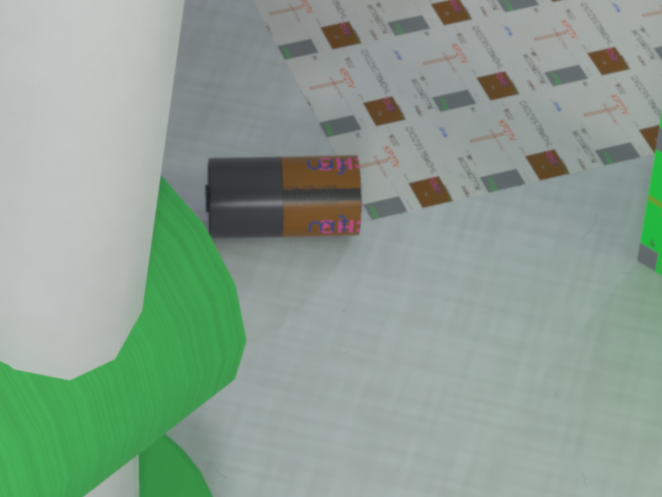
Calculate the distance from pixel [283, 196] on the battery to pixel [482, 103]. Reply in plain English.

Estimated: 128 mm.

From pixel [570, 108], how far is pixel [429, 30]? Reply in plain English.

About 78 mm.

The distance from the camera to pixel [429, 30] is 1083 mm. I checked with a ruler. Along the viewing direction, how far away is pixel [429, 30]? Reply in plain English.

The depth is 1083 mm.

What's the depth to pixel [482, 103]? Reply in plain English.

1052 mm.

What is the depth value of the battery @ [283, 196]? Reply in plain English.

970 mm from the camera.

